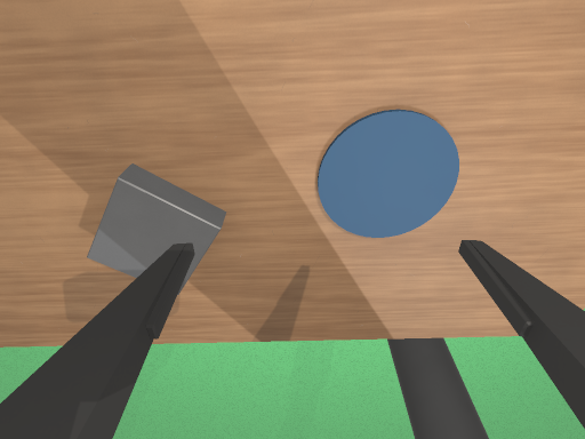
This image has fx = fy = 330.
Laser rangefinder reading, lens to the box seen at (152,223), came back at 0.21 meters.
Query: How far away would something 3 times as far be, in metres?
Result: 0.63
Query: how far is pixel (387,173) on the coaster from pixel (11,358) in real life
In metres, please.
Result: 2.34
